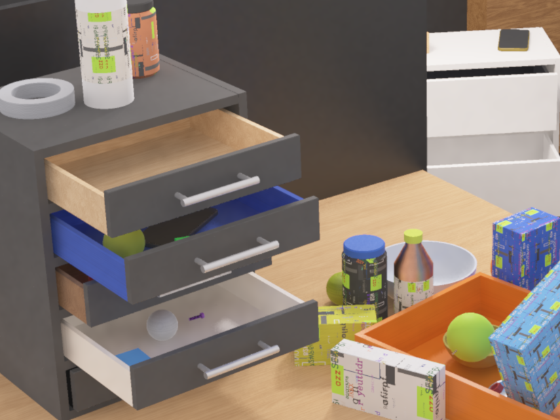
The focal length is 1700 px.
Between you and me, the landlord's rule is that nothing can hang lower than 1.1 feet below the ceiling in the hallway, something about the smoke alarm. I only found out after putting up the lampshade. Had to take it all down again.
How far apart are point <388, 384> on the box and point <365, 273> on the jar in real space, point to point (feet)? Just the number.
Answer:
0.9
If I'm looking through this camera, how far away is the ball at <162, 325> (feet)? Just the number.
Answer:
8.4
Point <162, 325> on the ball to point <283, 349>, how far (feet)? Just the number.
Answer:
0.6
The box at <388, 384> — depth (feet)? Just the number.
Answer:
8.3
